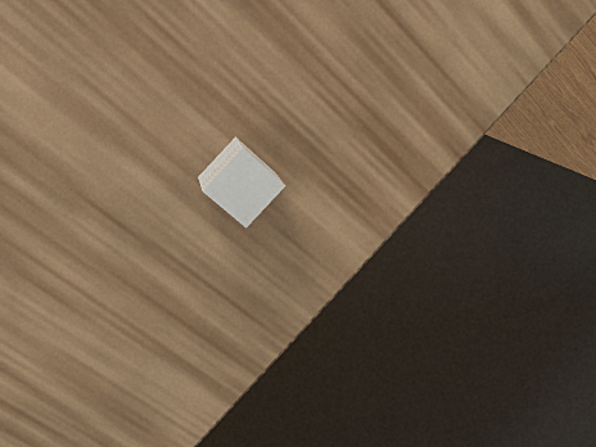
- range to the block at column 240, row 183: 27.5 cm.
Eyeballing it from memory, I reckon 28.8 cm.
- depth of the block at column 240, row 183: 27.5 cm.
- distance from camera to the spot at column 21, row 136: 27.6 cm.
